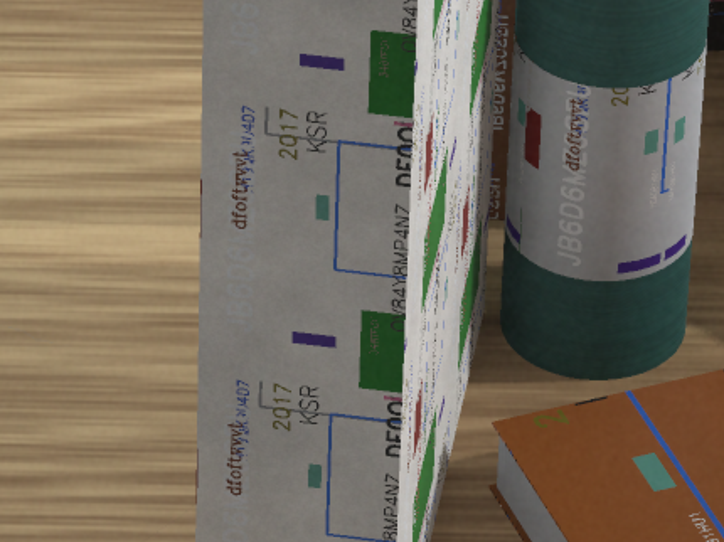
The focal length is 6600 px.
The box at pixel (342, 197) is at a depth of 1.86 metres.
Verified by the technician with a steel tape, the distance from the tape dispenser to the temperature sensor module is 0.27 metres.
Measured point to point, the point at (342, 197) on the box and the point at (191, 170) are 0.33 metres apart.
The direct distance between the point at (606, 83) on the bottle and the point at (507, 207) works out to 0.08 metres.
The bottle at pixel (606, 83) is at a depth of 2.03 metres.
